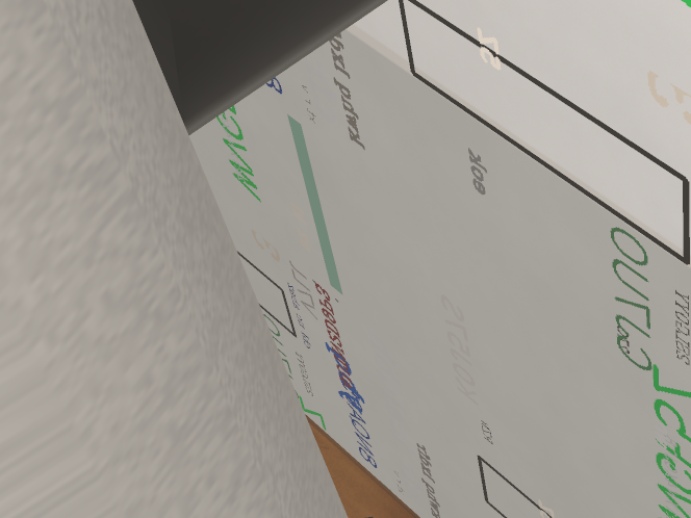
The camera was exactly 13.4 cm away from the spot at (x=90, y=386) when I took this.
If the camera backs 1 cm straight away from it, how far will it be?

That comes to 14.4 cm.

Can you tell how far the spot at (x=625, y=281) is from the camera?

Depth: 71.2 cm.

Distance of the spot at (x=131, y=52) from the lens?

That's 13.8 cm.

